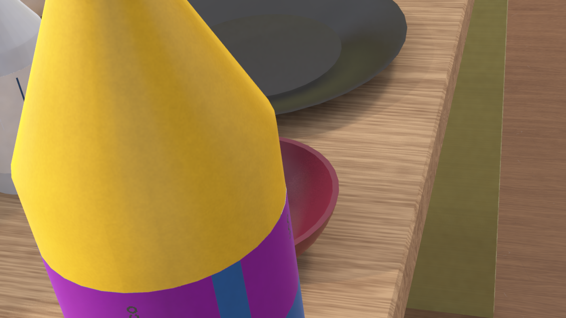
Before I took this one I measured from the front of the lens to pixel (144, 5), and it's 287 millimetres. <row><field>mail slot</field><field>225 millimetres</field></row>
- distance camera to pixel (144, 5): 287 millimetres
